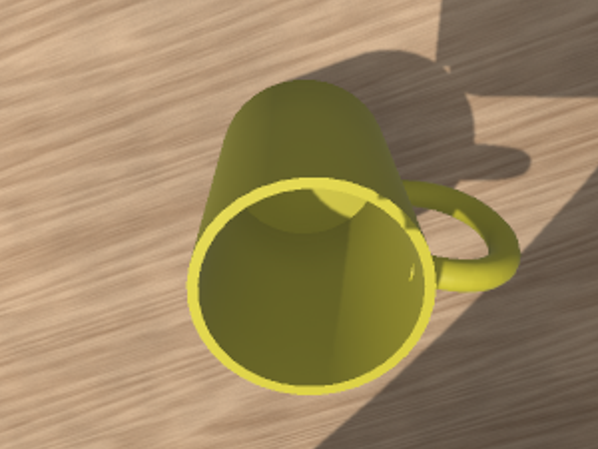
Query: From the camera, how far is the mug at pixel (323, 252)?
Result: 11 inches
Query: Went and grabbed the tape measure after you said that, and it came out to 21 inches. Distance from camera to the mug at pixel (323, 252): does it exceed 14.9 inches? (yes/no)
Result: yes
